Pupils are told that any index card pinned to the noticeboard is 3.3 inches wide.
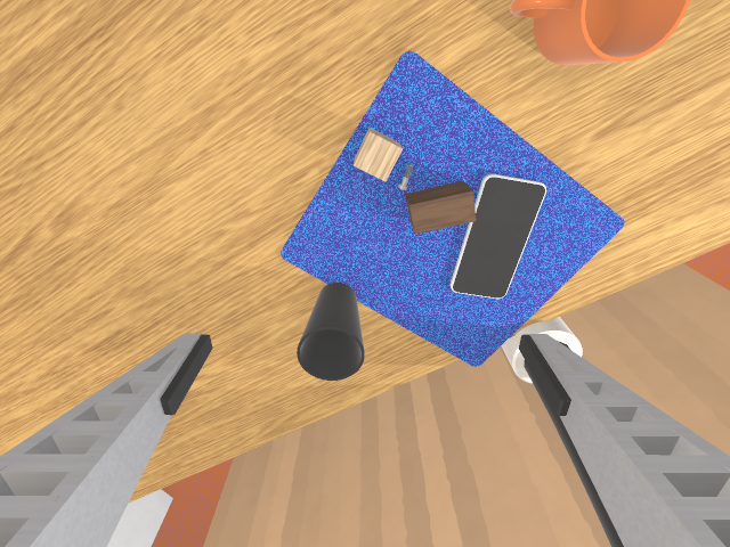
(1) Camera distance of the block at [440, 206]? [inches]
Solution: 15.1 inches, roughly.
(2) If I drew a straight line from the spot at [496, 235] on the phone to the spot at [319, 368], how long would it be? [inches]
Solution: Just about 9.7 inches.
